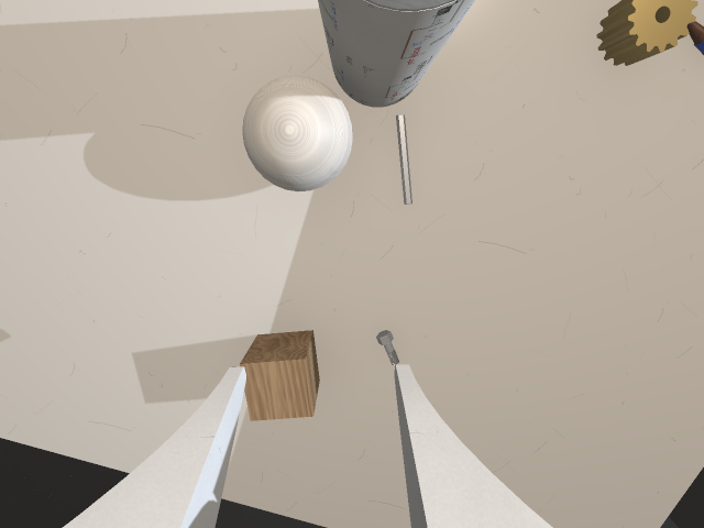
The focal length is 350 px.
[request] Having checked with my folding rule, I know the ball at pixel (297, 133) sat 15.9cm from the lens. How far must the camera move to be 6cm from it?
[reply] That comes to 9.9cm.
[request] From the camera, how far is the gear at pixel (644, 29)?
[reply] The depth is 17.6cm.
